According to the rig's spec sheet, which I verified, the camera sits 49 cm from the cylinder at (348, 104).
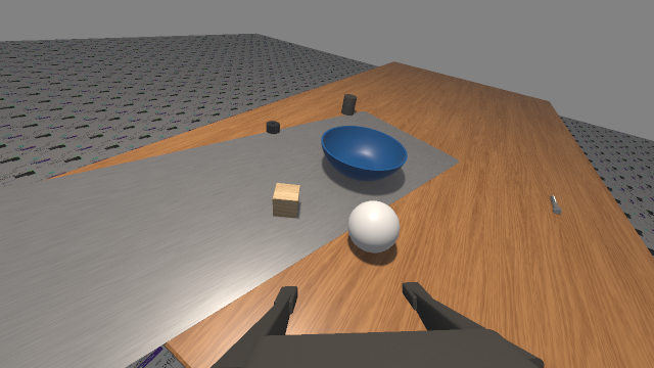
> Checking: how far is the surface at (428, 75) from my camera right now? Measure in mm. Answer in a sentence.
Seen from the camera, the surface at (428, 75) lies at a depth of 953 millimetres.
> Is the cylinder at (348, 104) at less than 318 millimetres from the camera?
No.
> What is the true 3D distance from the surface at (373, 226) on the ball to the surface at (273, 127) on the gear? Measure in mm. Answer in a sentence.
The direct distance between the surface at (373, 226) on the ball and the surface at (273, 127) on the gear works out to 258 millimetres.
